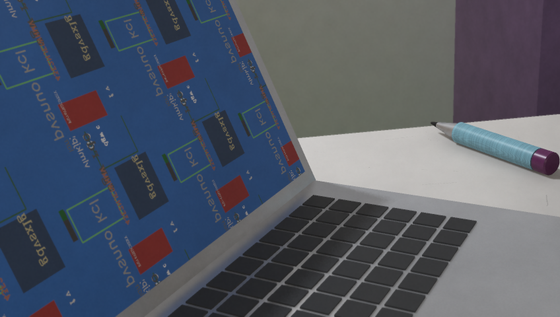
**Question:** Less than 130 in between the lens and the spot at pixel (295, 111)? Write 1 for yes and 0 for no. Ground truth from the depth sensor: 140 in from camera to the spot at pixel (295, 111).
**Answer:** 0

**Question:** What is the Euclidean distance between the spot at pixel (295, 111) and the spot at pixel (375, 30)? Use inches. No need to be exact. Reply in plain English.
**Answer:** 22 in

